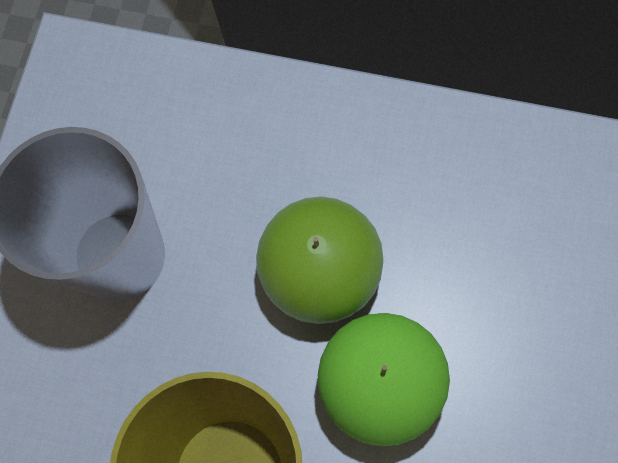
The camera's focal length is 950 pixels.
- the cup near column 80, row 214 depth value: 550 millimetres.
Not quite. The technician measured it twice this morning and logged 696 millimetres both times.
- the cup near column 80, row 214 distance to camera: 696 millimetres.
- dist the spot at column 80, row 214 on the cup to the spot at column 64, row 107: 106 millimetres.
